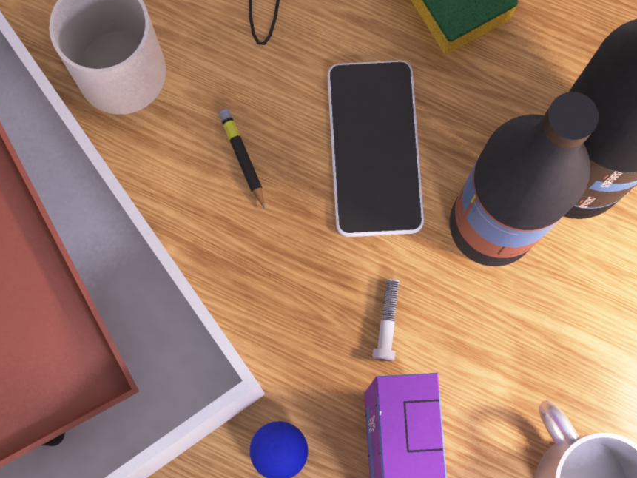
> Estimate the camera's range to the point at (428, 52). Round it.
~40 in
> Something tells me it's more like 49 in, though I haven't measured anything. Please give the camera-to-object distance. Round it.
~40 in
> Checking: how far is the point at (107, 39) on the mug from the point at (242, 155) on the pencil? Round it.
~6 in
